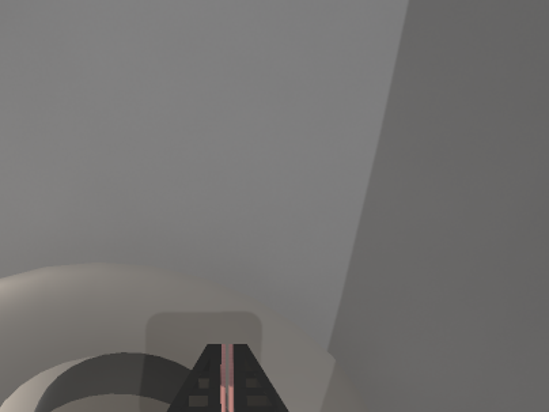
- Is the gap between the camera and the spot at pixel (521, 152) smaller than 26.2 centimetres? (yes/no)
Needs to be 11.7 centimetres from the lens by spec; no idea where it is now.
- Yes.
